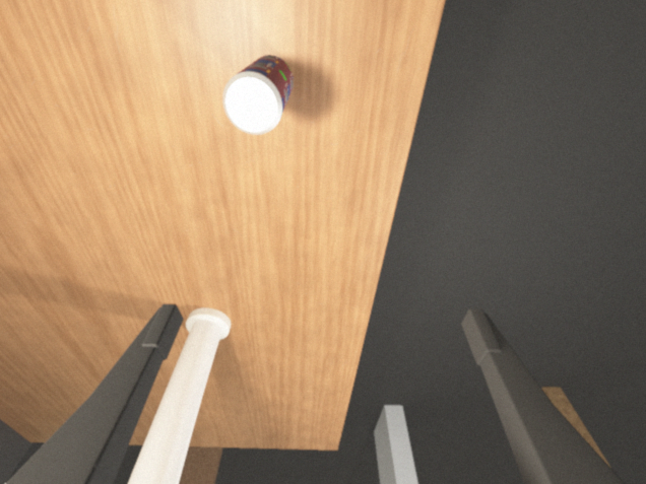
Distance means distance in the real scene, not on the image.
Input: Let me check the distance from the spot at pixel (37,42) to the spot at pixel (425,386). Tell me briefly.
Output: Roughly 245.5 cm in a straight line.
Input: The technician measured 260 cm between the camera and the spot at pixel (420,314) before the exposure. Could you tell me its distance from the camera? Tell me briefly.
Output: 260 cm from the camera.
